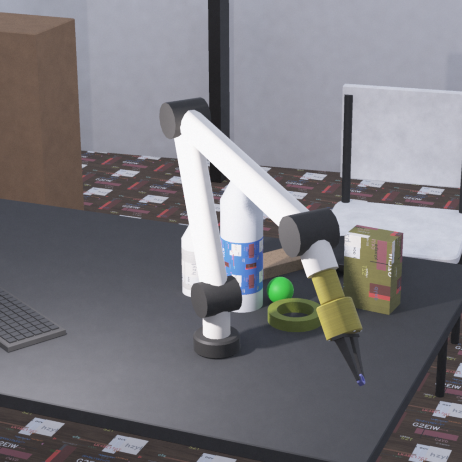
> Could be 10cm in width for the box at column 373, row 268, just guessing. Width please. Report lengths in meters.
About 0.12 m
